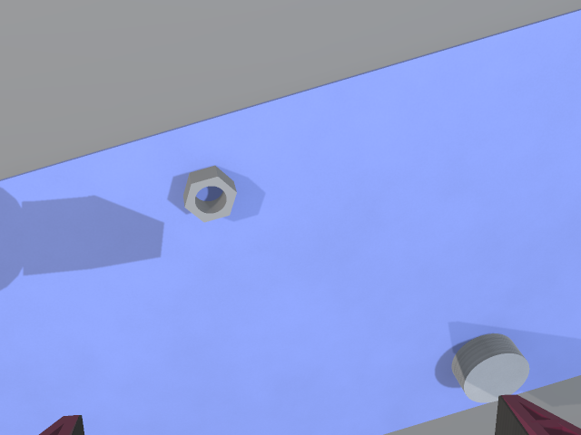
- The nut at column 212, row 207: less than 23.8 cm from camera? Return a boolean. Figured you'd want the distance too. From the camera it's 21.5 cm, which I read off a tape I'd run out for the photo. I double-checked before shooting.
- true
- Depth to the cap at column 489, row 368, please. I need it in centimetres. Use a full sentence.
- Seen from the camera, the cap at column 489, row 368 lies at a depth of 27.9 cm.
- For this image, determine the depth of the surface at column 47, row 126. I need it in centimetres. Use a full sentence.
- Relative to the camera, the surface at column 47, row 126 sits at a depth of 19.3 cm.
